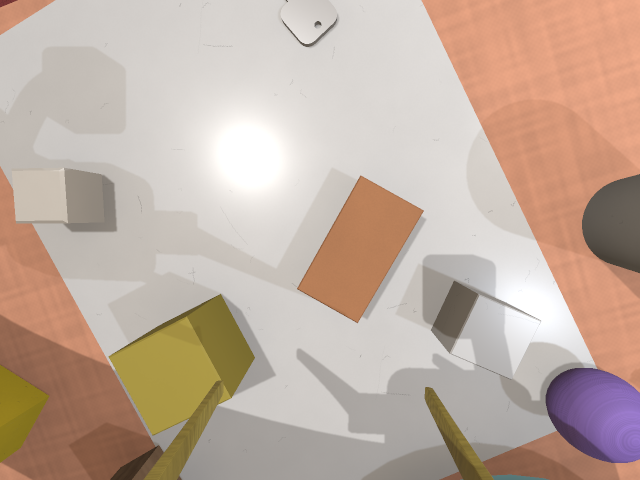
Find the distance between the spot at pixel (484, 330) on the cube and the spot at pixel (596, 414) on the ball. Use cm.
approx. 6 centimeters
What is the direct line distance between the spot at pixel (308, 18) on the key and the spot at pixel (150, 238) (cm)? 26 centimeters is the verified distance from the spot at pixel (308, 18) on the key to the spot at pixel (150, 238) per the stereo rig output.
26 centimeters
